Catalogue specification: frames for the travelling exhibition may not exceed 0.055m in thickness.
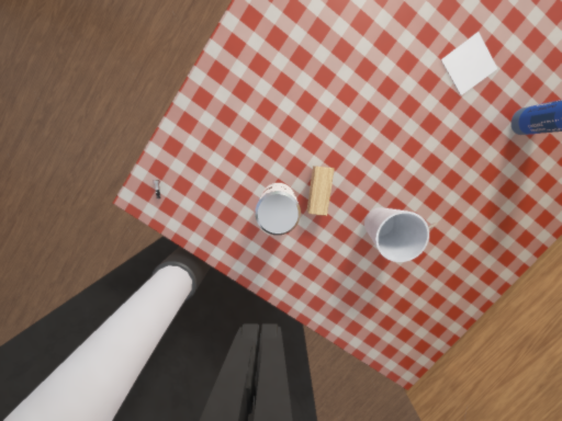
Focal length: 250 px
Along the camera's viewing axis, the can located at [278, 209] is 0.353m out.
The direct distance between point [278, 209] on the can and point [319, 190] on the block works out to 0.117m.
